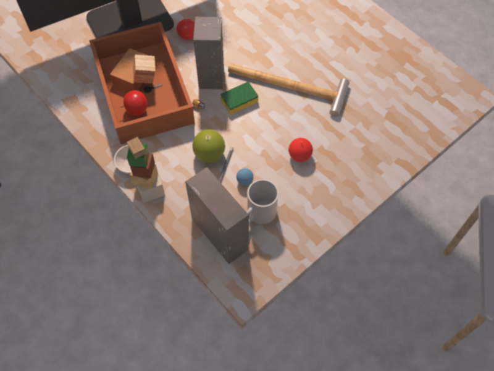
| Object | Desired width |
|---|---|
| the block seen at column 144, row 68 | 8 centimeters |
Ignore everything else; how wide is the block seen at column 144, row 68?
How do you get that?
Distance from the camera ≈ 157.3 cm
Endpoints: (133, 69), (154, 69)
Apparent size = 154 - 133 = 21 px
Focal length ≈ 610 px
Physical size = distance from the camera * apparent size / focal length = 157.3 * 21 / 610 = 5.4 cm
